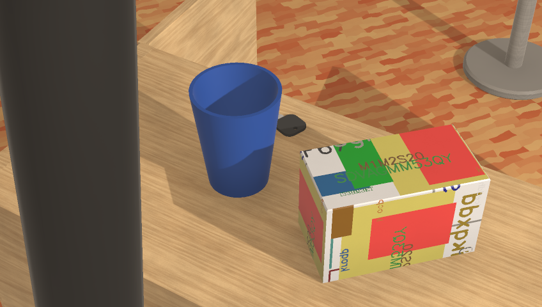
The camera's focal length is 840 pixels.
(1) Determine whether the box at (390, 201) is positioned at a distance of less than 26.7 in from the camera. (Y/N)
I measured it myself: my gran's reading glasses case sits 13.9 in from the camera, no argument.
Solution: Y
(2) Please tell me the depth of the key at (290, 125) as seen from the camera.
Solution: about 29.2 in
